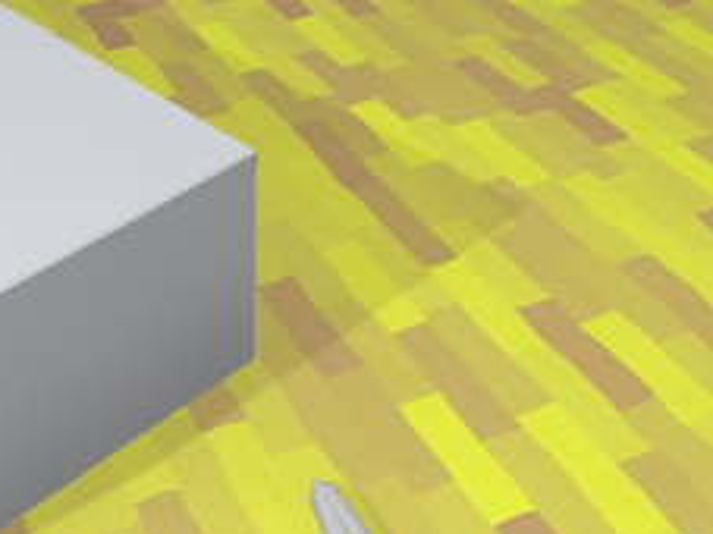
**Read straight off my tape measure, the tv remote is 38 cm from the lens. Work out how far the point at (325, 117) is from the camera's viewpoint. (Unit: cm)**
The range from the camera to the point at (325, 117) is 37.5 cm.

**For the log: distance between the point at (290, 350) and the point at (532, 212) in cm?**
A string stretched from the point at (290, 350) to the point at (532, 212) would measure 8.8 cm.

